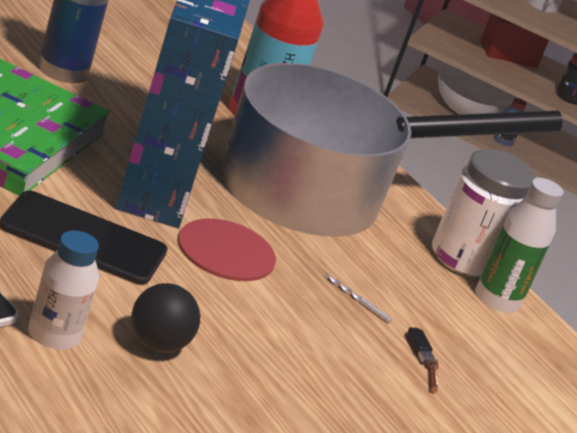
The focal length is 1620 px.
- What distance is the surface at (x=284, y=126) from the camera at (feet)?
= 5.5
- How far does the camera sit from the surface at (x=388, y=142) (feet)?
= 5.3
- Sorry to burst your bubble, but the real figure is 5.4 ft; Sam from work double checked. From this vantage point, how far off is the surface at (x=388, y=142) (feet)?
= 5.4
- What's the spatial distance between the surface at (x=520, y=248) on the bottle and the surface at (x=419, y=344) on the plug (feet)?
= 0.5
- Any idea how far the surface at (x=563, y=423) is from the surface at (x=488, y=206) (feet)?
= 0.8
